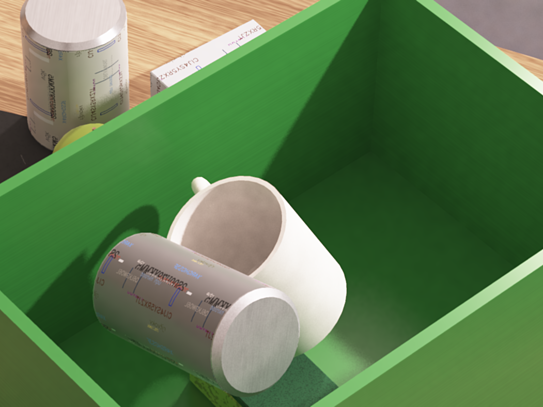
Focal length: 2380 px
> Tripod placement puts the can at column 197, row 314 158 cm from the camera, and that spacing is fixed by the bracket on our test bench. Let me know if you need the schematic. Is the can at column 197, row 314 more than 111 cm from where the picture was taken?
yes
